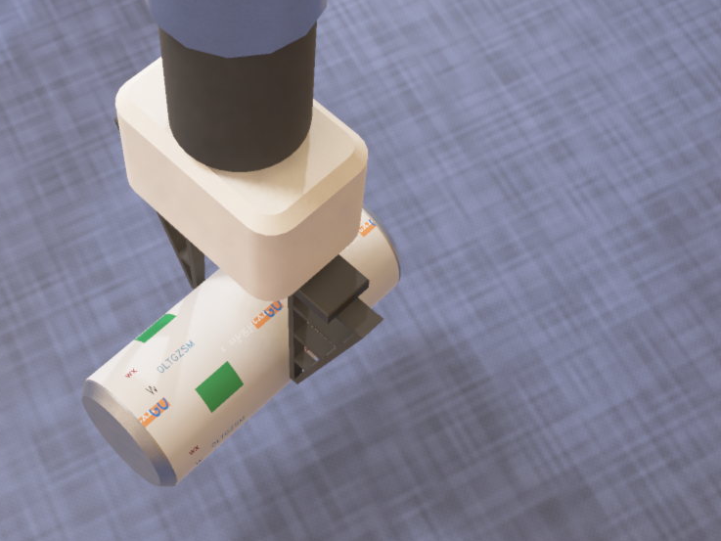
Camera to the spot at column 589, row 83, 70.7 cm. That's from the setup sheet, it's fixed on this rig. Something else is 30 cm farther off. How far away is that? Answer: 100.7 cm
